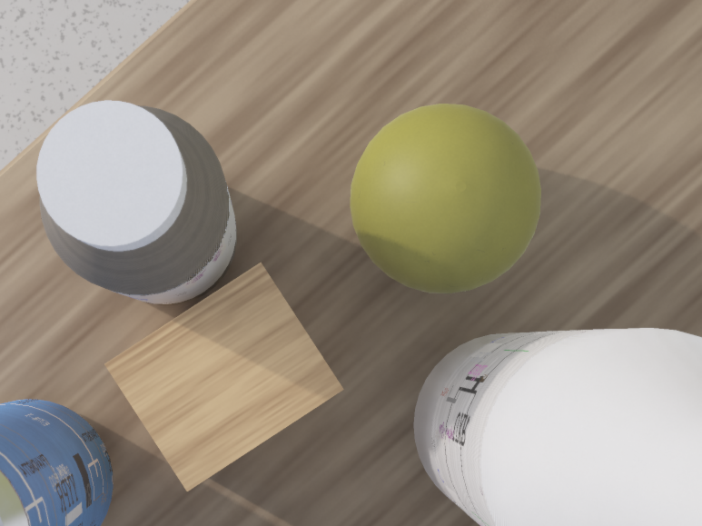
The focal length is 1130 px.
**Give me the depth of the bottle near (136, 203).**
23.2 cm.

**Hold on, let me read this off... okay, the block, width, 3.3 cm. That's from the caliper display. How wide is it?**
3.3 cm.

